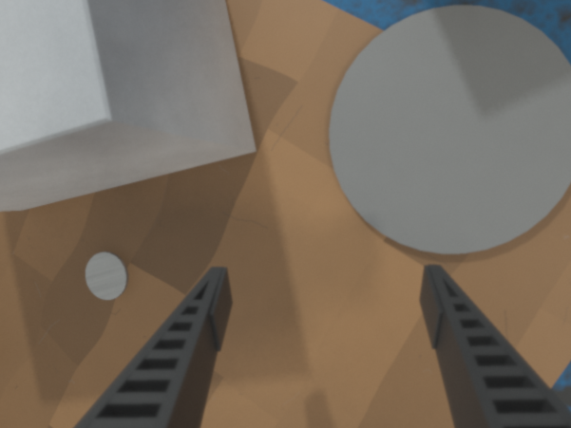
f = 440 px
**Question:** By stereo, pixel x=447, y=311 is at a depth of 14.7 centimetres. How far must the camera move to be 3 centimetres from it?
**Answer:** 11.7 centimetres.

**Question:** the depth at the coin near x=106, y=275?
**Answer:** 28.7 centimetres.

